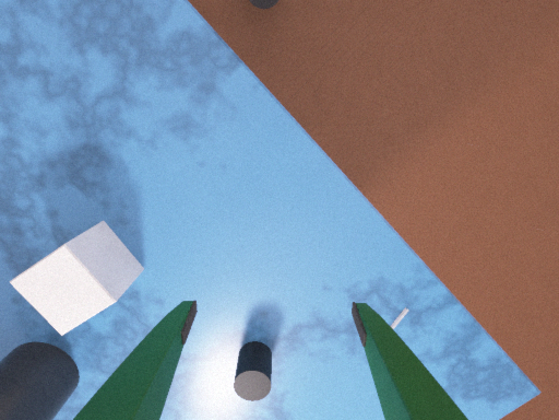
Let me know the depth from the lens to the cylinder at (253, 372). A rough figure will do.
Approximately 27 cm
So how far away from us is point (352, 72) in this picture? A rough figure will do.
Approximately 84 cm
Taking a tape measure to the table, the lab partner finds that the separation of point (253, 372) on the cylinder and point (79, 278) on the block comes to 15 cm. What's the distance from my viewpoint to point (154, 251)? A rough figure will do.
Approximately 27 cm
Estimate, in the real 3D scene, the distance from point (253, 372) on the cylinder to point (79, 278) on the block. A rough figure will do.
15 cm
